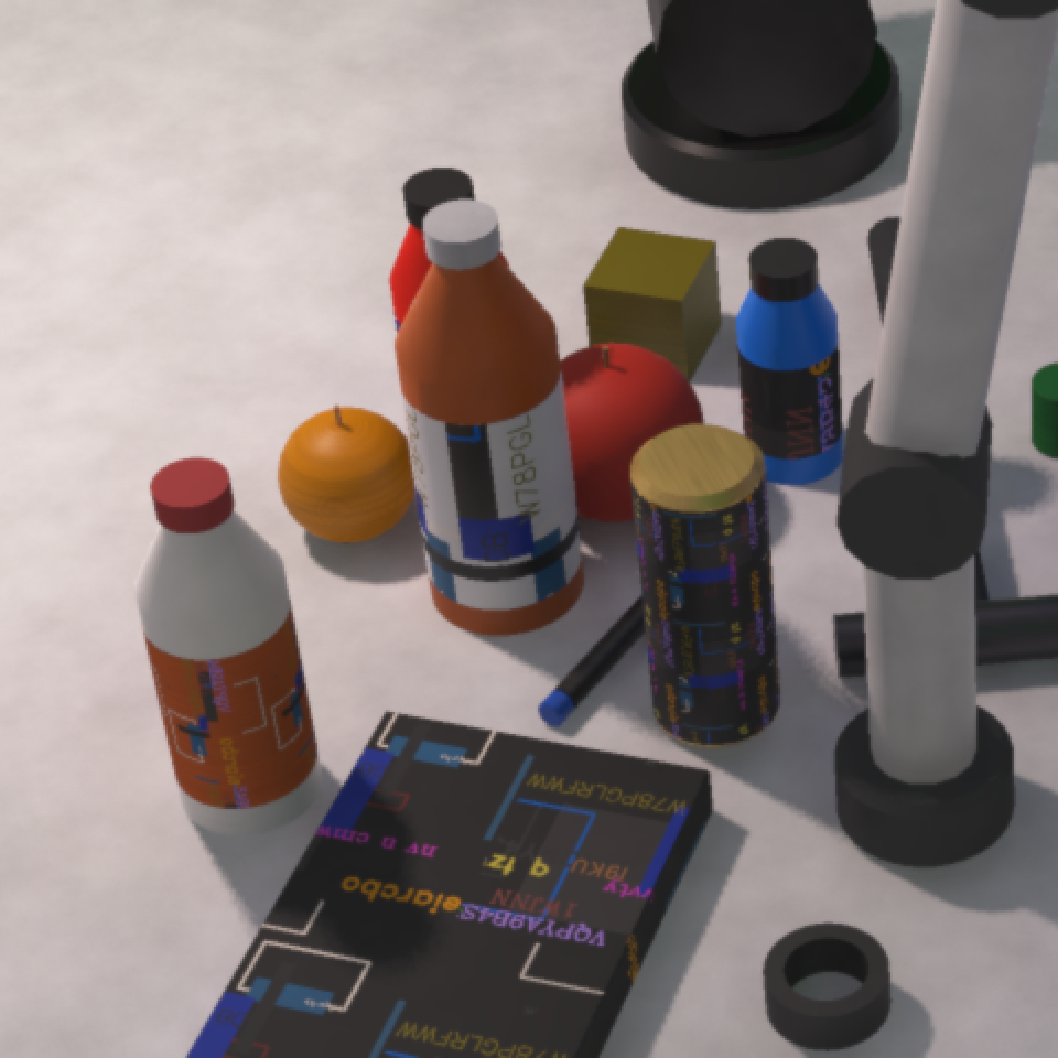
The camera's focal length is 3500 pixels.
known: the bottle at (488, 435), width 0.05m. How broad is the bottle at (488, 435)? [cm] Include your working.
Actual span = 5.0 cm (given)
No estimate is needed, so the answer is 5.0 cm.
